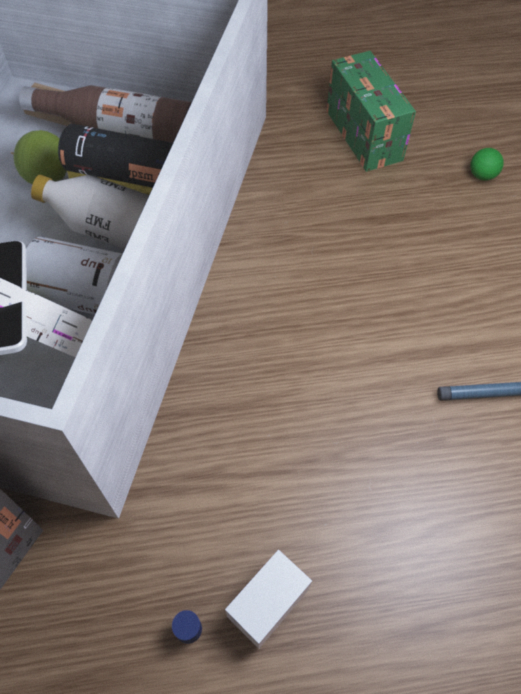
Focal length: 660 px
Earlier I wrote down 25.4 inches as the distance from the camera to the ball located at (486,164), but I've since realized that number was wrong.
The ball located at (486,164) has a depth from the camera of 33.7 inches.
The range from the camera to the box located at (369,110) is 32.8 inches.
